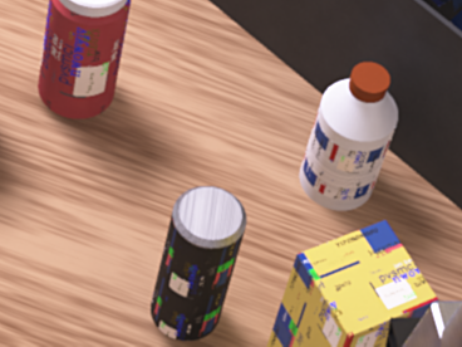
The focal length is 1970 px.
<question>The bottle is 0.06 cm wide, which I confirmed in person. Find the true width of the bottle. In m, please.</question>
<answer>I think there's been a mix-up: it looks like 0.06 m, not 0.06 cm.</answer>
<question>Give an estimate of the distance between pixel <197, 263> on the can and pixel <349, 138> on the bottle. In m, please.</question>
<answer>0.18 m.</answer>
